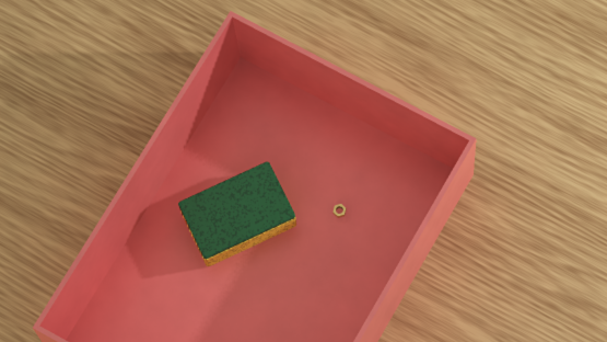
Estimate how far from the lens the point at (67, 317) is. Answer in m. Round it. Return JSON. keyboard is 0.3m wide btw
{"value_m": 2.3}

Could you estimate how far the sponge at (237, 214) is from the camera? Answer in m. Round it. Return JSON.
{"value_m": 2.3}

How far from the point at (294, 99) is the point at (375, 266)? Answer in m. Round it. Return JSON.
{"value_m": 0.2}

